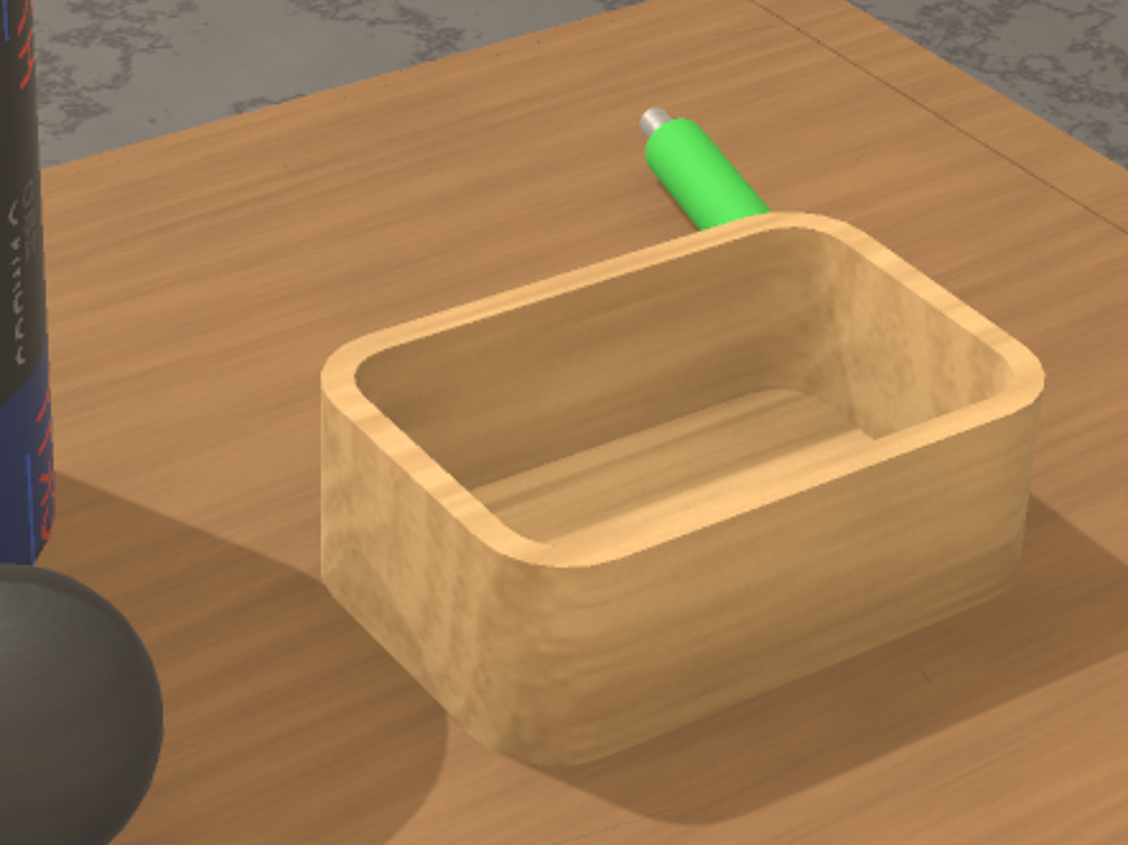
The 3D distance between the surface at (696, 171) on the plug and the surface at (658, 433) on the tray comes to 2.8 inches.
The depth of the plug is 22 inches.
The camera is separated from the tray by 19.7 inches.
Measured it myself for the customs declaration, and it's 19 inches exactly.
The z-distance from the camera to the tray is 19 inches.
